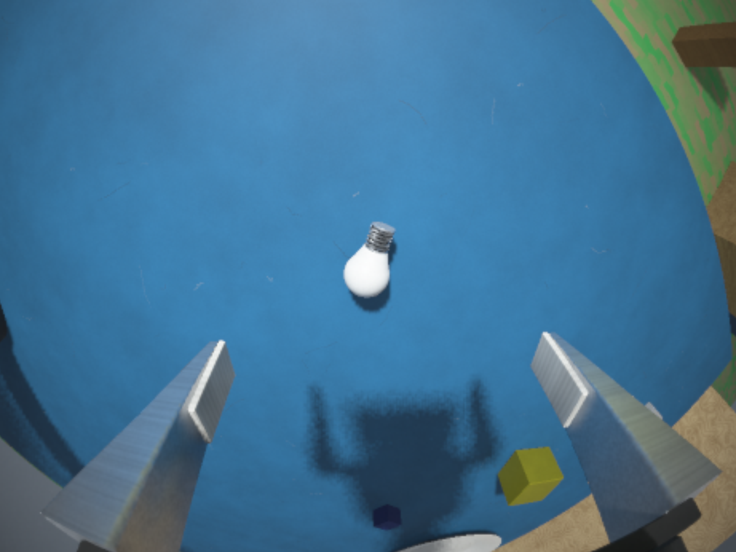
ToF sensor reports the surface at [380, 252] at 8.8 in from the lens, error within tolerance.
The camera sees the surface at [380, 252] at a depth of 8.8 in.
